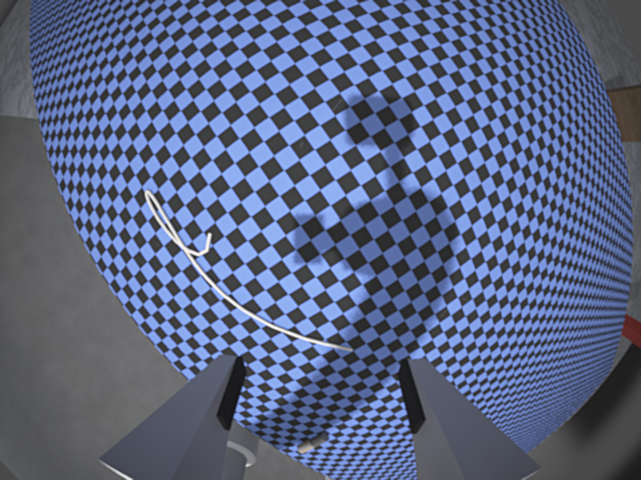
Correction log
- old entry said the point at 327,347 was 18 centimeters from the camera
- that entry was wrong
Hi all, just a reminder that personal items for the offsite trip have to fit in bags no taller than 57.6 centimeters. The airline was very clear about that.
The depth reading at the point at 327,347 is 22.7 centimeters.
